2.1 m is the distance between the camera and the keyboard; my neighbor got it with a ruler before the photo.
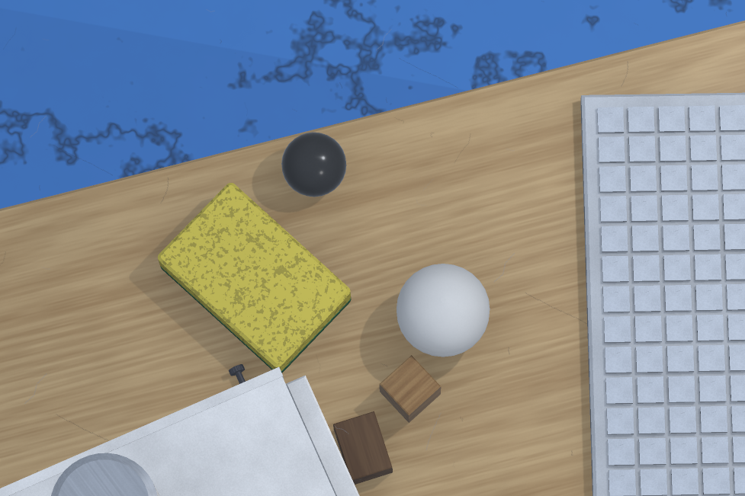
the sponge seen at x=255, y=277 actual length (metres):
0.11
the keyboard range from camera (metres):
2.1
